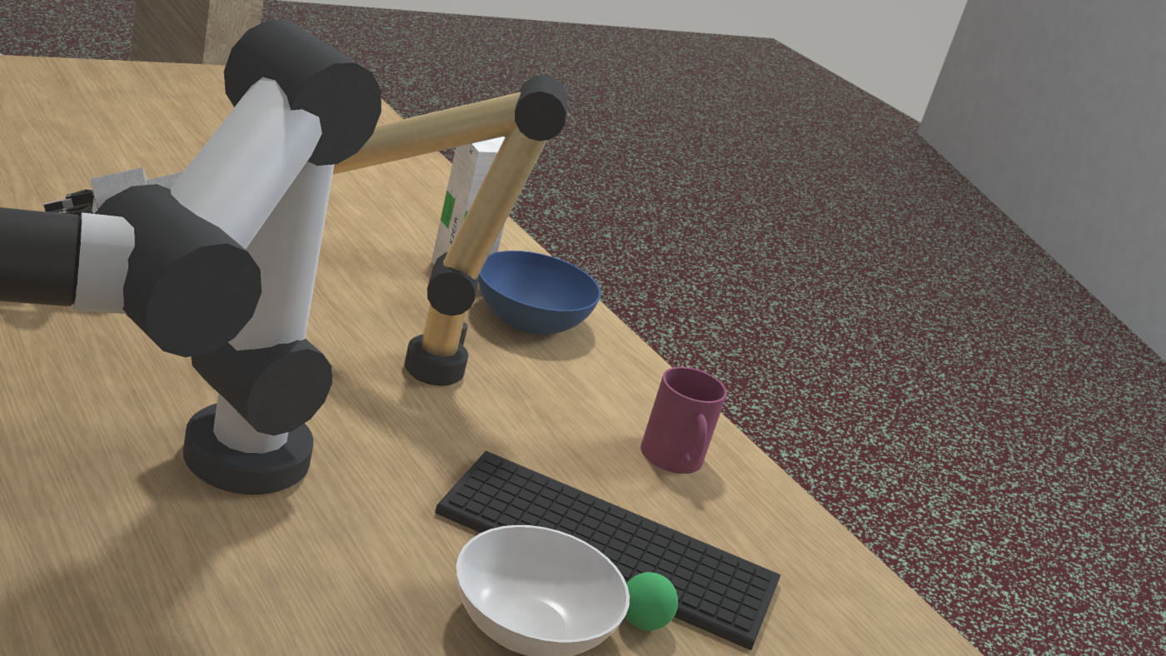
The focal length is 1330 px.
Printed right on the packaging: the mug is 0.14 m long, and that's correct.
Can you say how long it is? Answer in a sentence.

It's 0.14 m, as stated.

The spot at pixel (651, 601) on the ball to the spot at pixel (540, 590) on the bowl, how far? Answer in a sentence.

I get 0.13 m.

